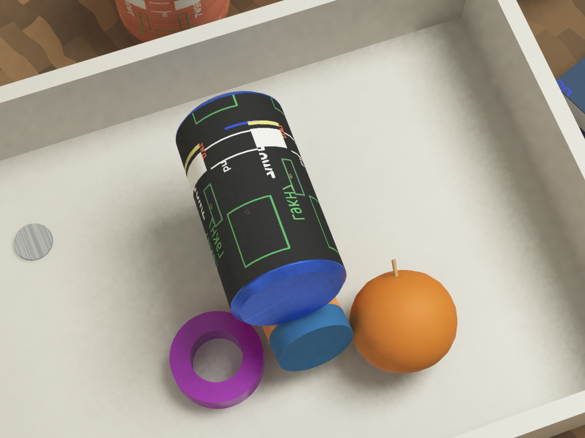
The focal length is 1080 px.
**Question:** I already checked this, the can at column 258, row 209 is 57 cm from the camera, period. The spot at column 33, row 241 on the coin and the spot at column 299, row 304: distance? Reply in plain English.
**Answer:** From the spot at column 33, row 241 on the coin to the spot at column 299, row 304 it is 20.3 cm.

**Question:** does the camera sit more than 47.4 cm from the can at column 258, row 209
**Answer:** yep

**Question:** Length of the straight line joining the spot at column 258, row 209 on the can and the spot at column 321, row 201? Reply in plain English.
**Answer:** A string stretched from the spot at column 258, row 209 on the can to the spot at column 321, row 201 would measure 13.9 cm.

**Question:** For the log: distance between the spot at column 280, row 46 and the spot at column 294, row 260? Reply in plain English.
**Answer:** The vector from the spot at column 280, row 46 to the spot at column 294, row 260 has a length of 20.2 cm.

